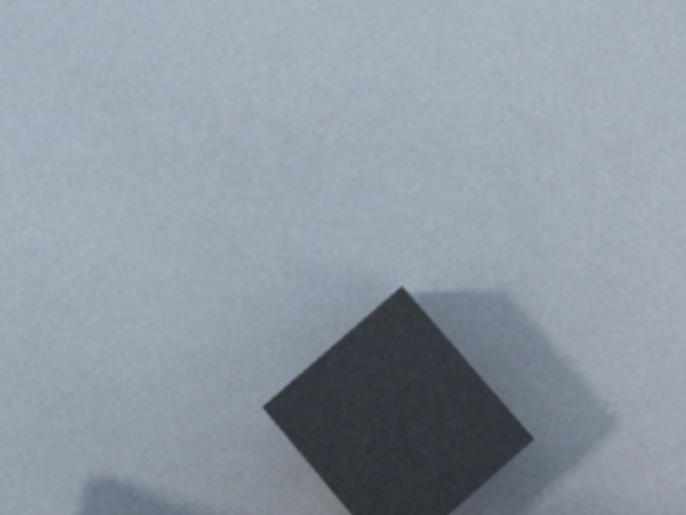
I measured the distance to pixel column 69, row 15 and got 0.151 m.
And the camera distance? 0.151 m
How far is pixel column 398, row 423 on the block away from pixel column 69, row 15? 0.082 m
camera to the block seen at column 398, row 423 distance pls 0.121 m
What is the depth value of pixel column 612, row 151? 0.141 m
